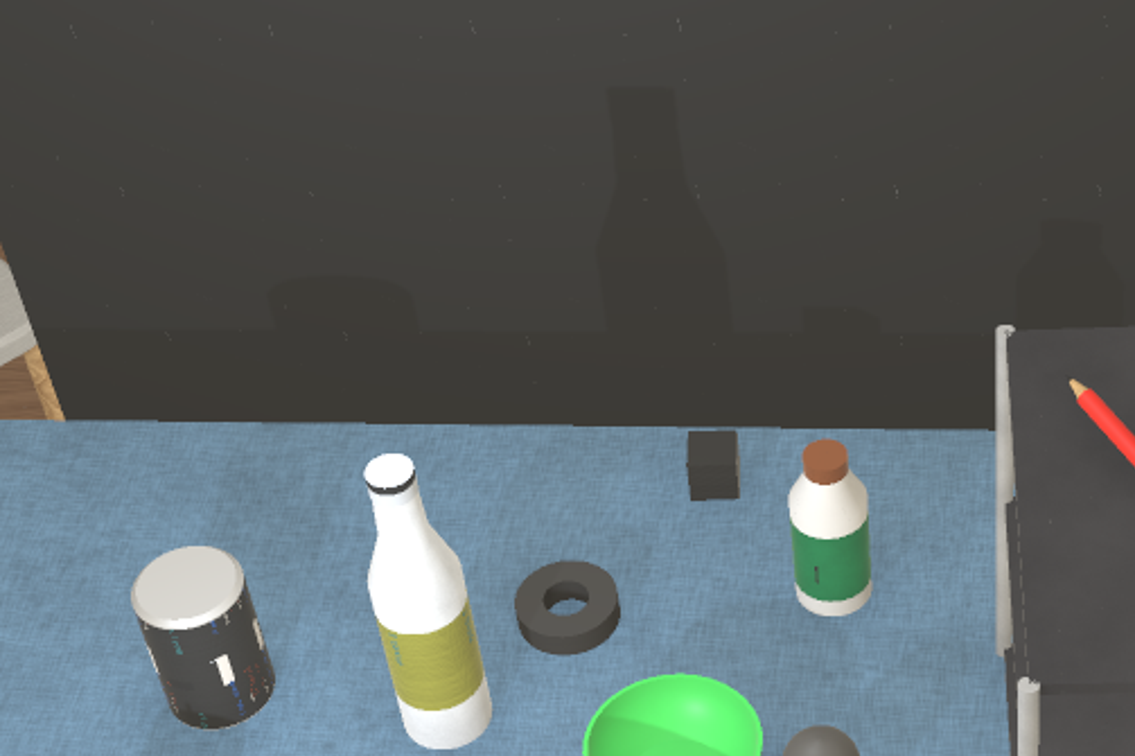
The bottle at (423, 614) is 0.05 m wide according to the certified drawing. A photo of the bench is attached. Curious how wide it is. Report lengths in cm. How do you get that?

Actual span ≈ 5.0 cm (your figure)
Answer: 5.0 cm
